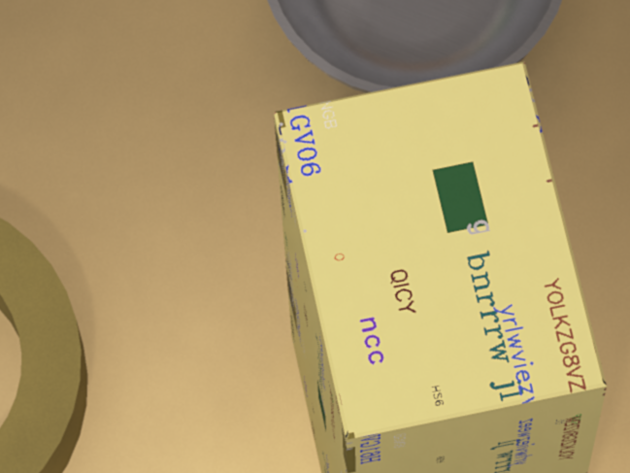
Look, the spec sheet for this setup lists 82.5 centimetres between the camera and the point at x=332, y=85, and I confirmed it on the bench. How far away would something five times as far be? 412.5 centimetres
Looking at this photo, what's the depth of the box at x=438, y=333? approx. 64.5 centimetres
